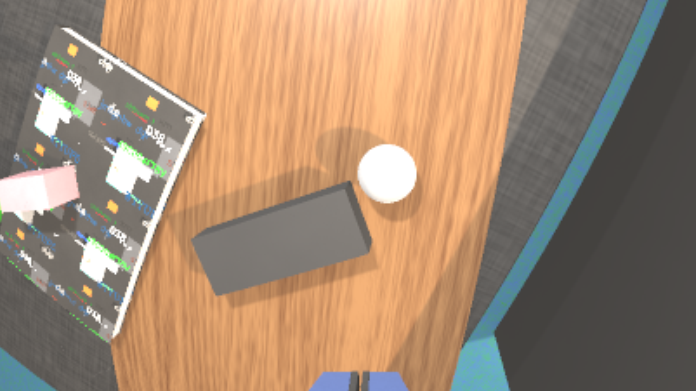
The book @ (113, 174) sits 348 millimeters from the camera.
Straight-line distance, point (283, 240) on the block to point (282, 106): 97 millimeters.
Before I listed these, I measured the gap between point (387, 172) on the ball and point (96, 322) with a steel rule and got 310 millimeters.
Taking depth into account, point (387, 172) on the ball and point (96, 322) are 310 millimeters apart.
